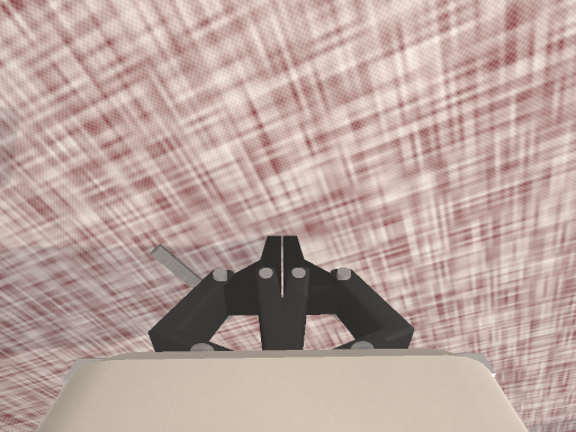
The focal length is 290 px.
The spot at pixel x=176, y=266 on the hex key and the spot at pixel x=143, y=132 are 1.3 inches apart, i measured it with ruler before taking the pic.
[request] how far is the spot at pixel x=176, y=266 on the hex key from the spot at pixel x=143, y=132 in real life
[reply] 1.3 inches
